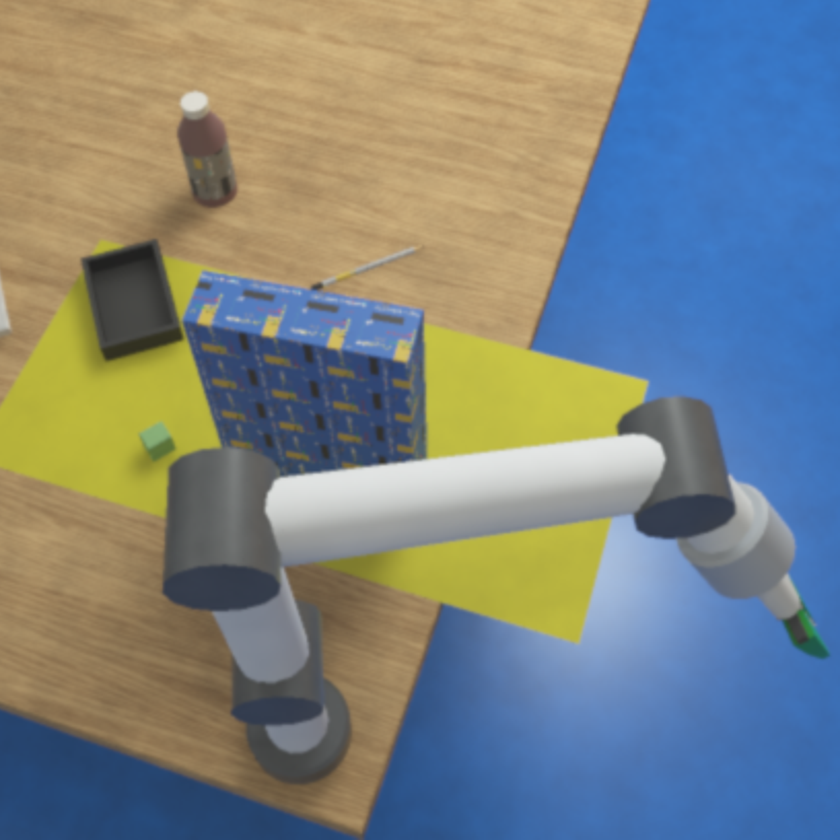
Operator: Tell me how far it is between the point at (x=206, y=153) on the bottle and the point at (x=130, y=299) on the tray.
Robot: 19 cm
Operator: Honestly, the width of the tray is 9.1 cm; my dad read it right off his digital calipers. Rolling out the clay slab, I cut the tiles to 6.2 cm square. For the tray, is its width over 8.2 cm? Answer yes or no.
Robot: yes
